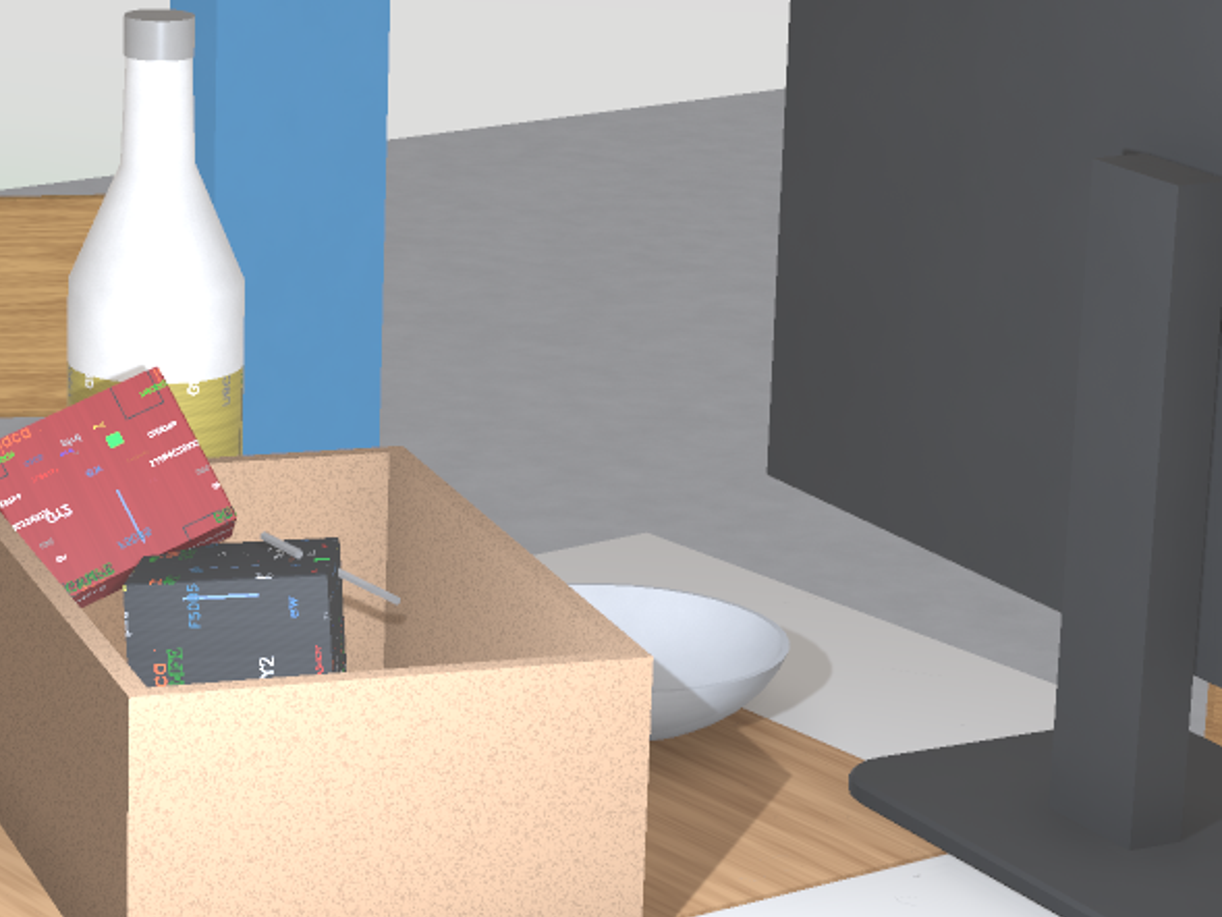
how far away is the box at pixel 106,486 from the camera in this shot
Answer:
1.87 m.
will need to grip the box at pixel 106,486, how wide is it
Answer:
0.08 m.
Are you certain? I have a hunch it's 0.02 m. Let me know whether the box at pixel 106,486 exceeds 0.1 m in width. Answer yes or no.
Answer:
No.
